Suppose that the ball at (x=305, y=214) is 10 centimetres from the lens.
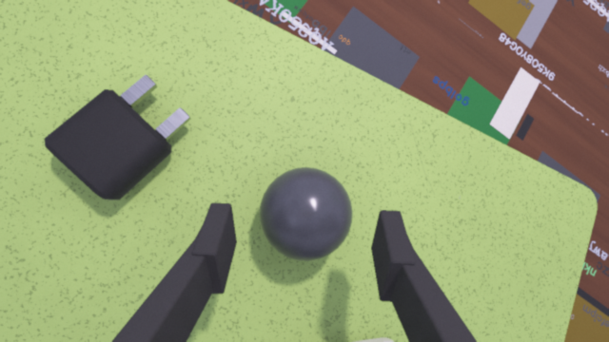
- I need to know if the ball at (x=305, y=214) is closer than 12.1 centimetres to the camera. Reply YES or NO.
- YES
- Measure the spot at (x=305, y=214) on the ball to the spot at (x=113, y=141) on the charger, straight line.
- approximately 6.8 centimetres
